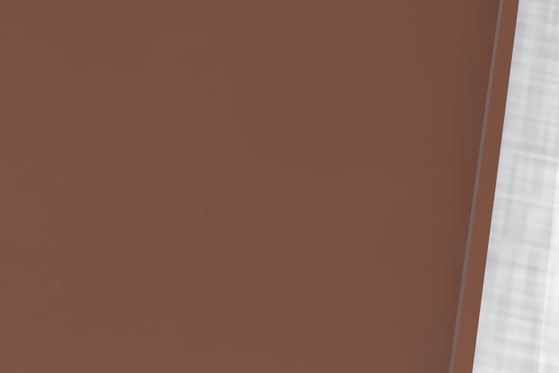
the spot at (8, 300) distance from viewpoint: 48.2 centimeters
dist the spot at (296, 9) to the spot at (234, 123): 6.7 centimeters
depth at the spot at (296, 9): 56.9 centimeters
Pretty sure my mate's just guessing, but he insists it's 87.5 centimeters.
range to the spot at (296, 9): 56.9 centimeters
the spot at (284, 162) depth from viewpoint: 52.3 centimeters
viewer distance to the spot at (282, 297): 48.9 centimeters
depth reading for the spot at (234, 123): 53.3 centimeters
